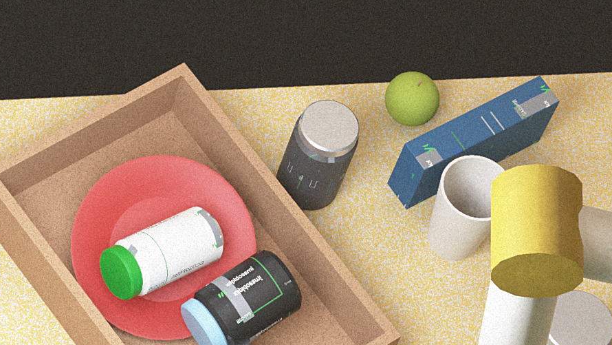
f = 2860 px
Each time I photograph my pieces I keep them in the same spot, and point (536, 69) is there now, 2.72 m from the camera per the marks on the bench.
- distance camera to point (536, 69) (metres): 2.72
